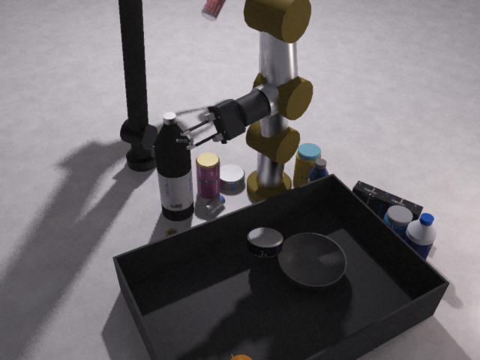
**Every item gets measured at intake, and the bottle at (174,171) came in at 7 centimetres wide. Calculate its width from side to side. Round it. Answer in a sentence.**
I'll go with the given 7 centimetres.

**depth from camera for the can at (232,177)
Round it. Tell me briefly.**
112 centimetres.

